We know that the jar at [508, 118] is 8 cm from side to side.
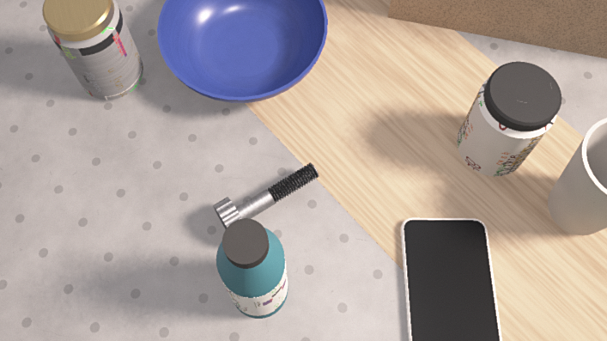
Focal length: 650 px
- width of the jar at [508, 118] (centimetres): 8
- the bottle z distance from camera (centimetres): 57
